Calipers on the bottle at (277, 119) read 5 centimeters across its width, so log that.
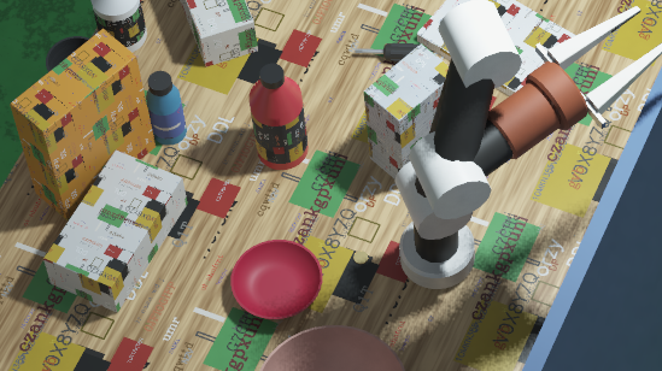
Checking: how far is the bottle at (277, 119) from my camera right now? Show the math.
Physical size = 5.0 cm, as given
Endpoints: (252, 120), (303, 112)
Apparent size = √((303 - 252)² + (120 - 112)²) = 52 px
Focal length ≈ 2790 px
Depth = focal length · physical size / apparent size = 2790 · 5.0 / 52 = 268.3 cm
